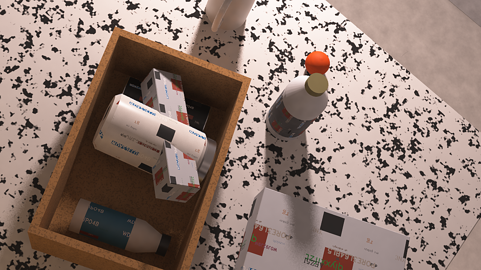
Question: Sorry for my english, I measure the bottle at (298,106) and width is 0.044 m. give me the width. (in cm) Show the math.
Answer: True size ≈ 4.4 cm (from the question)
There's nothing to calculate: the width is 4.4 cm.
